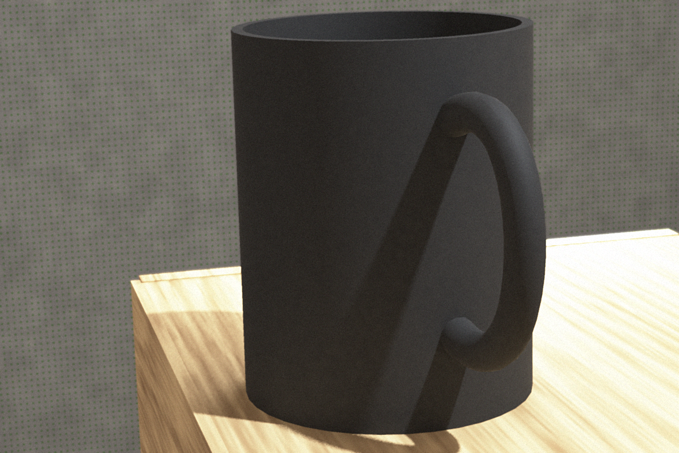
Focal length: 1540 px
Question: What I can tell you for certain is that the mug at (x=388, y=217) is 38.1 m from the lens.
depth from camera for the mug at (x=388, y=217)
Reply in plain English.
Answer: I think there's been a mix-up: it looks like 38.1cm, not 38.1 m.

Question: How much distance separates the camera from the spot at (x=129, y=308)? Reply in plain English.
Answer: Close to 295.3cm.

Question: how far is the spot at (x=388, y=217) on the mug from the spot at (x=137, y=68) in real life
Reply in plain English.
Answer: Around 252.5cm.

